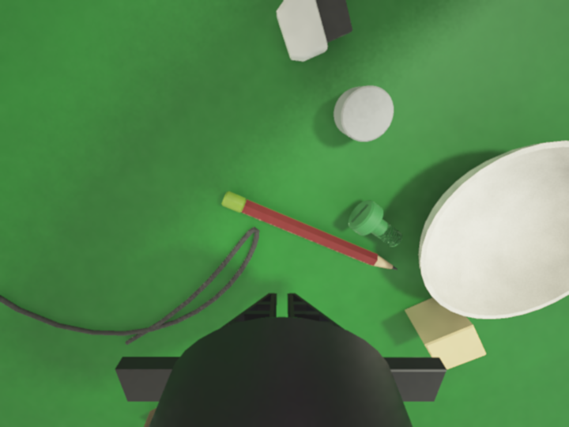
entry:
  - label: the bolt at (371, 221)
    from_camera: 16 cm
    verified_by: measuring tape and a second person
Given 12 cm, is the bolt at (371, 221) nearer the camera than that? No
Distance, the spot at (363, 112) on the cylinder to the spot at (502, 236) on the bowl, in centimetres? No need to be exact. 14
